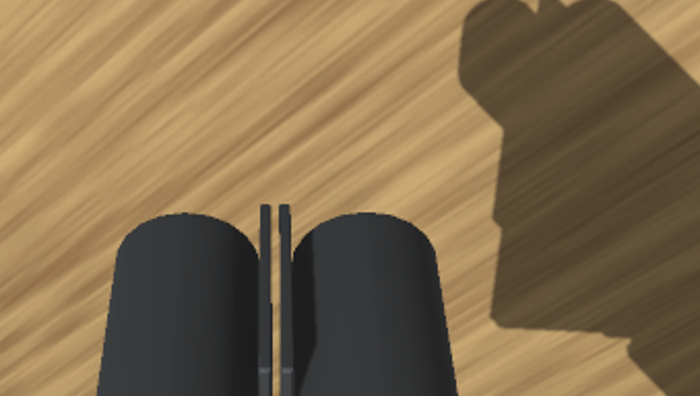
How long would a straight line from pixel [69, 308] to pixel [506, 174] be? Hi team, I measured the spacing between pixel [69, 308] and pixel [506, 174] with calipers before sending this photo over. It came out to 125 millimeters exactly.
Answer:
125 millimeters.
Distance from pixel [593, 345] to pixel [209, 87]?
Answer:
119 millimeters.
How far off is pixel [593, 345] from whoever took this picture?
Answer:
334 millimeters.
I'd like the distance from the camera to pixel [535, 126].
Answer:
296 millimeters.
